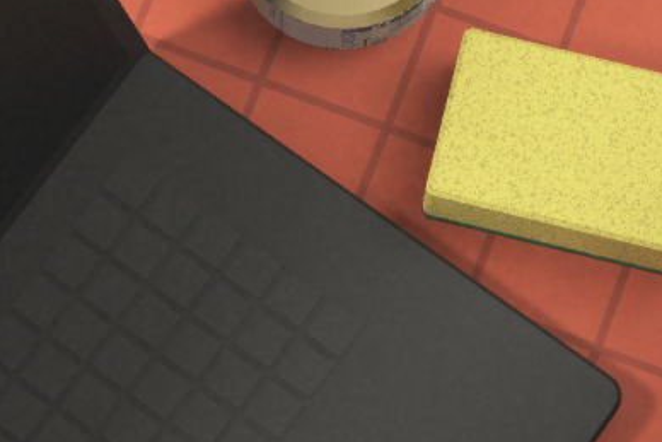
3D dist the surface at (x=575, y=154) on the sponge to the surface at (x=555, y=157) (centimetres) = 0.8
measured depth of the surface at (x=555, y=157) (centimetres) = 101.3
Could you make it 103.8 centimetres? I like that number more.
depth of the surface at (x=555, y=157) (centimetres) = 101.3
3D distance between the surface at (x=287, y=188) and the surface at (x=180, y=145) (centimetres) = 4.4
